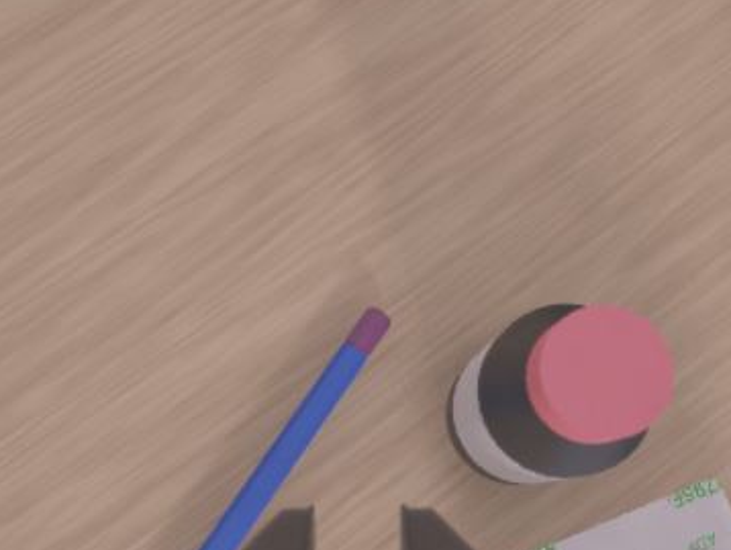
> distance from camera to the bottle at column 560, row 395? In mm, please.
199 mm
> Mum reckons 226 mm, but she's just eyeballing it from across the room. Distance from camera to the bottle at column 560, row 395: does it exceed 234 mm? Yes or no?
no
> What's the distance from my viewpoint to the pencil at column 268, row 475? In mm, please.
272 mm
